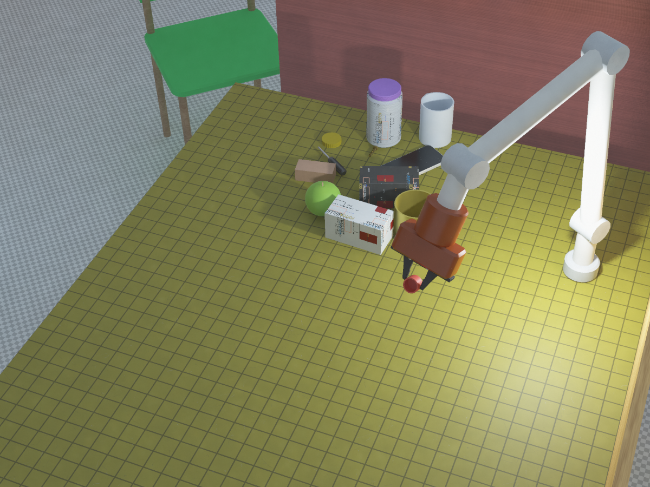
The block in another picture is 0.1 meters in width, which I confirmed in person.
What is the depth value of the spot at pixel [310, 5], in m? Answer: 2.7
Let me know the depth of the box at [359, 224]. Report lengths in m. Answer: 2.1
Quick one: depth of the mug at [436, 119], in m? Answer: 2.3
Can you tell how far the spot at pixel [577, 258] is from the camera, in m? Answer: 2
